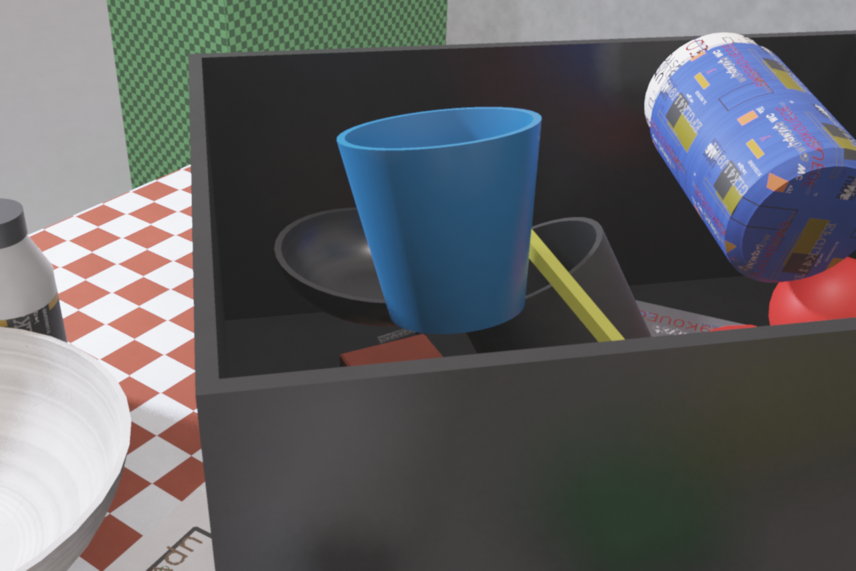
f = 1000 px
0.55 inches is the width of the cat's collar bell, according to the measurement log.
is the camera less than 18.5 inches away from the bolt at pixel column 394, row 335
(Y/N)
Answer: N
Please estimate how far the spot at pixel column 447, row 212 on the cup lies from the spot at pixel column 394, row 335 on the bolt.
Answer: 9.7 inches
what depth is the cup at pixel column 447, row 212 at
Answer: 14.2 inches
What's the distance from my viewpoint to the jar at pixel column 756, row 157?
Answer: 18.3 inches
